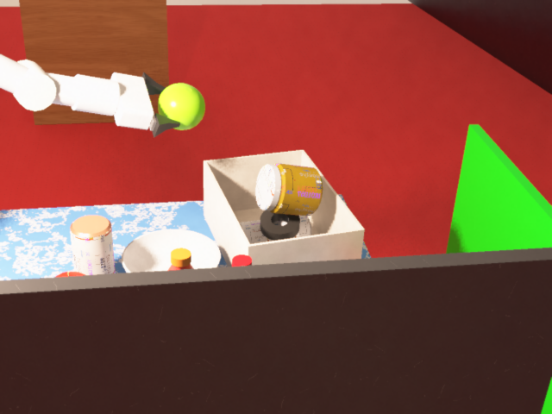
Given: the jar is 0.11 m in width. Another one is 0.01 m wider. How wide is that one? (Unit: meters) 0.12 m
